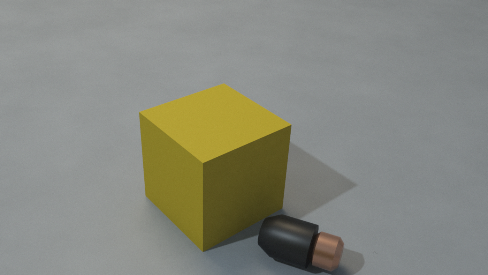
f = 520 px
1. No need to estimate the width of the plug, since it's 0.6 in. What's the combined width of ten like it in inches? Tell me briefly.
That comes to 6 in.
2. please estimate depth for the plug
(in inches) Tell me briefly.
The camera is 6.9 in from the plug.
